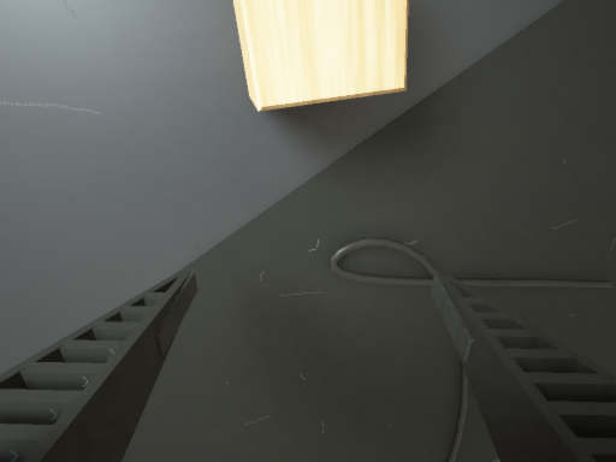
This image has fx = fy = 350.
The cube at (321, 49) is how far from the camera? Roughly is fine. 10 cm
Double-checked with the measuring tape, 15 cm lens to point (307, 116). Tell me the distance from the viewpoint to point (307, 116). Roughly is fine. 15 cm
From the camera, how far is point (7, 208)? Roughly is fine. 14 cm
